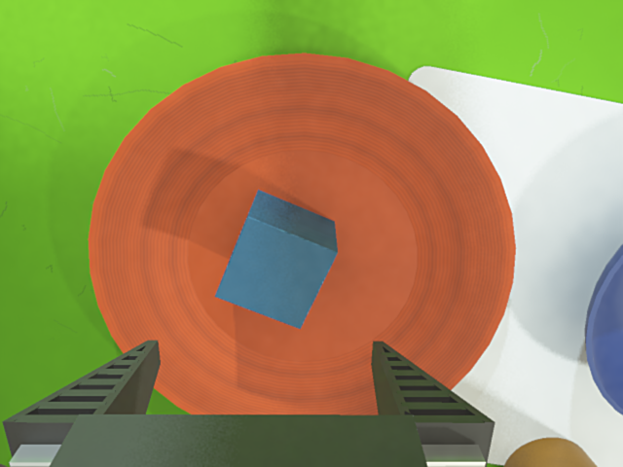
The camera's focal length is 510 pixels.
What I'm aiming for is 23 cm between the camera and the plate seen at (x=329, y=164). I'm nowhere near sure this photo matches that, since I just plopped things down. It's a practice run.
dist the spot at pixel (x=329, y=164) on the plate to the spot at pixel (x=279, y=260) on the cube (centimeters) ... 6
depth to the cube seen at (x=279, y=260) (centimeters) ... 24
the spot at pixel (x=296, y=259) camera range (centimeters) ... 24
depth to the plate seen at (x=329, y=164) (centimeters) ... 27
